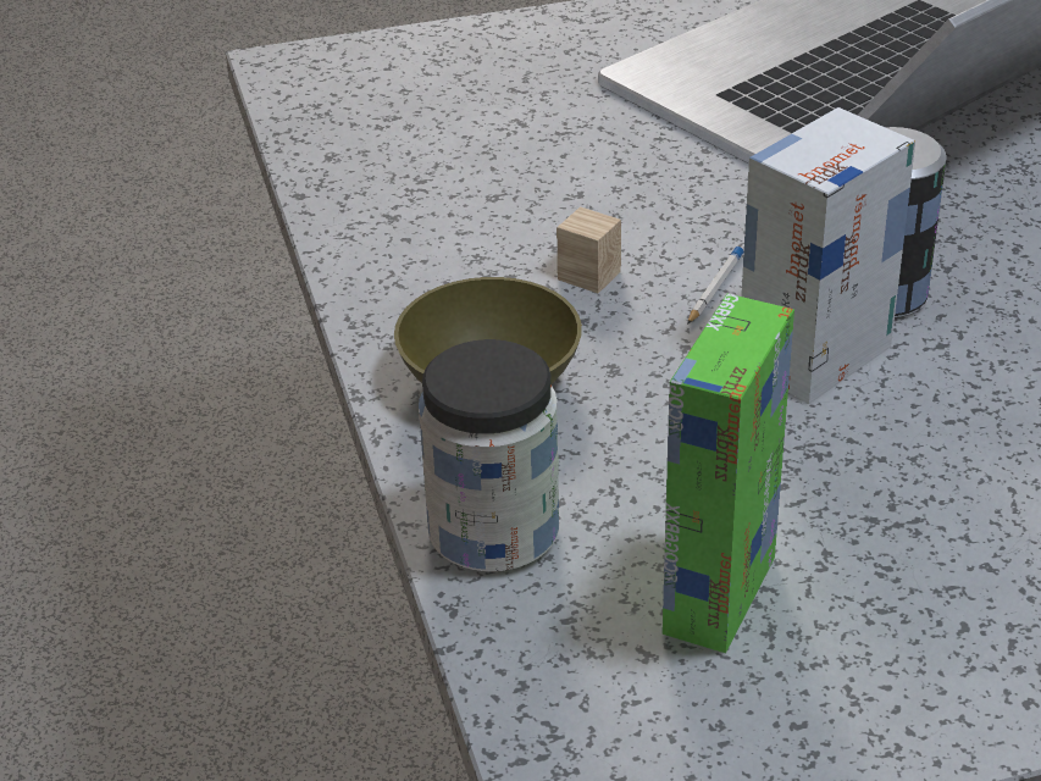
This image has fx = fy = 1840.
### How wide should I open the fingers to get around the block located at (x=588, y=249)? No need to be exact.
5 cm.

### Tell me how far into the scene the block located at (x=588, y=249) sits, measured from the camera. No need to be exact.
131 cm.

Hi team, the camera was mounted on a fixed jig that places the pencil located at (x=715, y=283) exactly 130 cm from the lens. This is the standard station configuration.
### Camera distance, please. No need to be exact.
130 cm.

